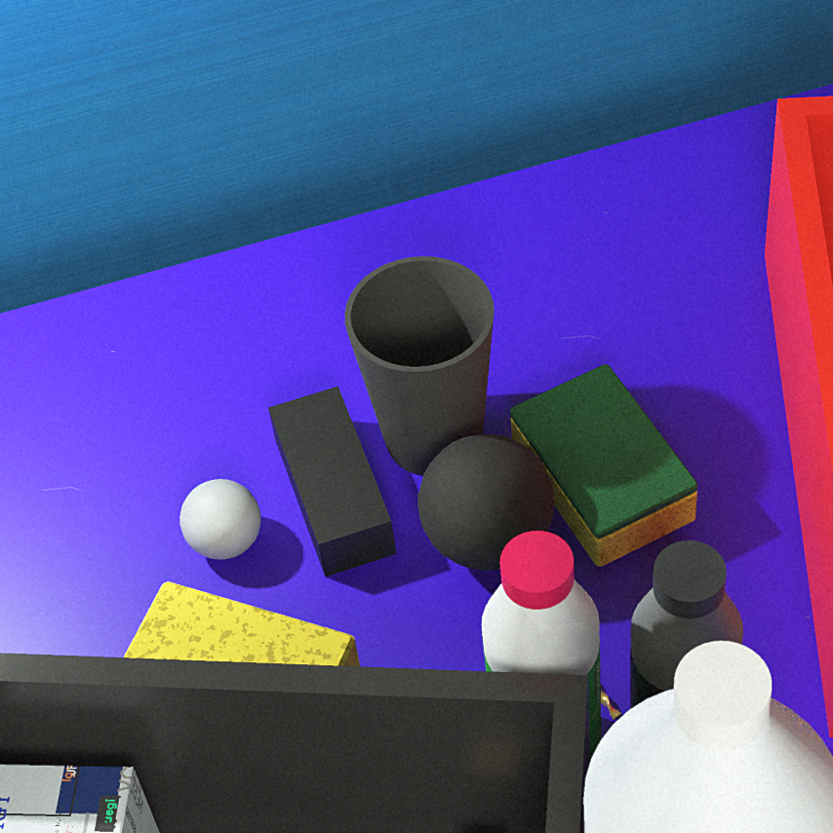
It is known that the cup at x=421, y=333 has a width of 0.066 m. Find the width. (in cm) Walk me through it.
Real span = 6.6 cm (from the question)
Answer: 6.6 cm
